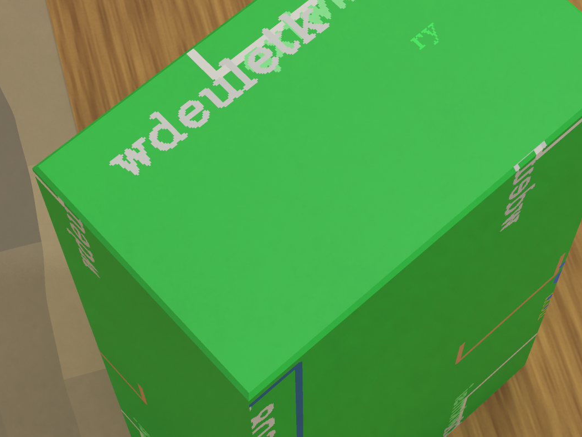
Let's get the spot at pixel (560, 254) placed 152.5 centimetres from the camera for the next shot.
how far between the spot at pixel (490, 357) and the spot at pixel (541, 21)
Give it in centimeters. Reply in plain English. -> Taking depth into account, the spot at pixel (490, 357) and the spot at pixel (541, 21) are 11.8 centimetres apart.
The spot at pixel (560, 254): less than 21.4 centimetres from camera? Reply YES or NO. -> NO
